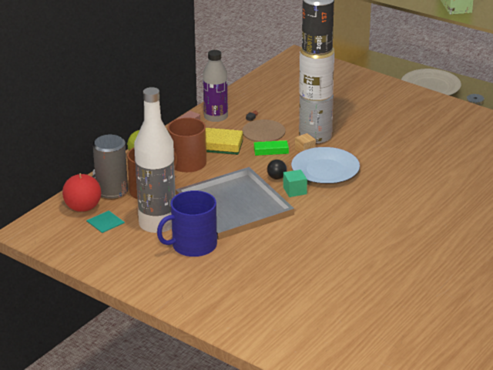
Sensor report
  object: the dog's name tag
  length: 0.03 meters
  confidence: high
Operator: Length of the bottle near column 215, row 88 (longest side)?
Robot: 0.17 meters
